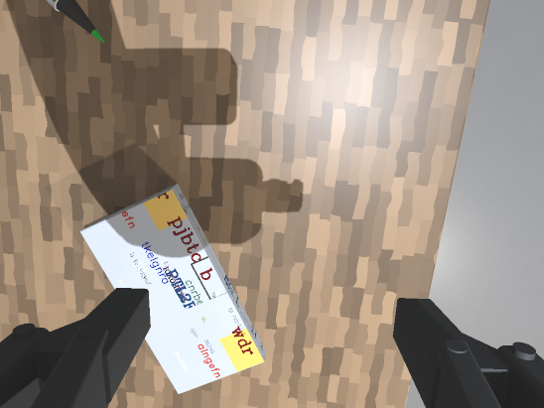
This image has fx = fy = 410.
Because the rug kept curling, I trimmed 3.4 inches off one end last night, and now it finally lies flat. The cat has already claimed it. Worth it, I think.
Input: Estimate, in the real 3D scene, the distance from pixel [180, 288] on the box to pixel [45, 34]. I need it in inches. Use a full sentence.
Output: The distance from pixel [180, 288] on the box to pixel [45, 34] is 9.4 inches.
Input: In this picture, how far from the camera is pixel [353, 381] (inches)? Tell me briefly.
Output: The scene depth at pixel [353, 381] is 16.1 inches.
